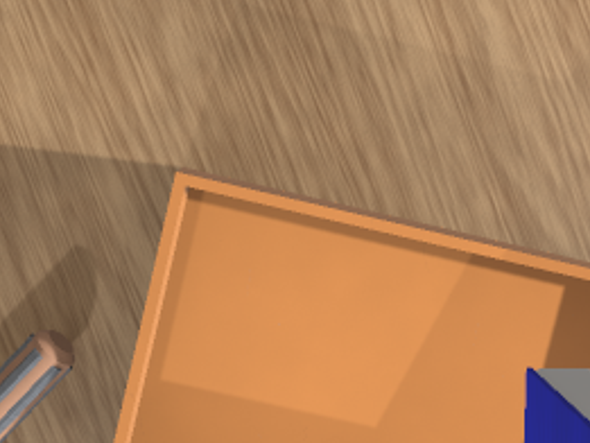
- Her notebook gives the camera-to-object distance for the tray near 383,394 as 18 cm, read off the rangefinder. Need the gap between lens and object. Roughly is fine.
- 18 cm.
